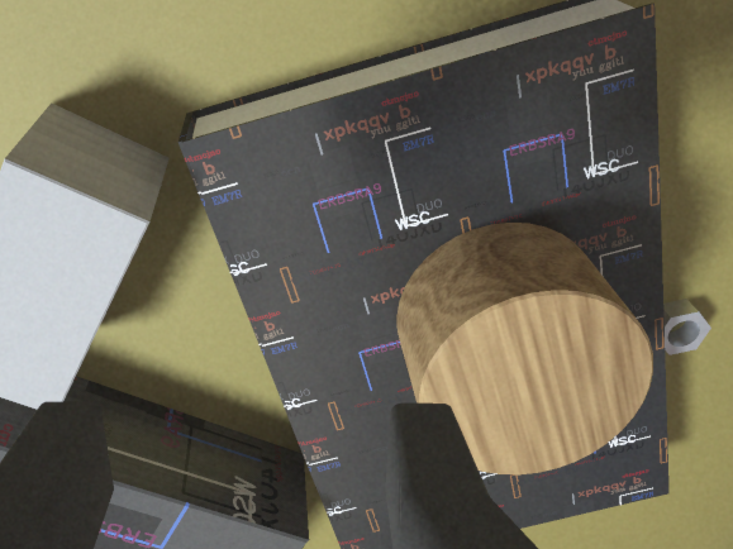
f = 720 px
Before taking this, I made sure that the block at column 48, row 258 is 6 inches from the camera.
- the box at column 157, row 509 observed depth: 8 inches
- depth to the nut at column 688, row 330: 9 inches
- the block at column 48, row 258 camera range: 6 inches
